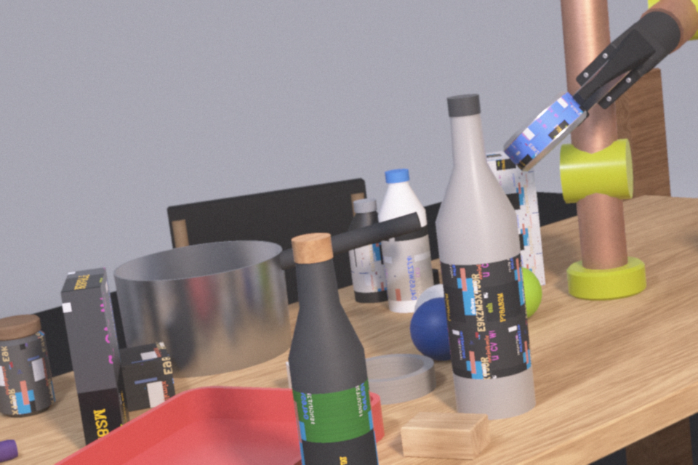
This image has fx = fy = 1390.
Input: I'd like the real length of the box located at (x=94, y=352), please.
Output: about 0.16 m
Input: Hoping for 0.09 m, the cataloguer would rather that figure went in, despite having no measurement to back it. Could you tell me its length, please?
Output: about 0.16 m
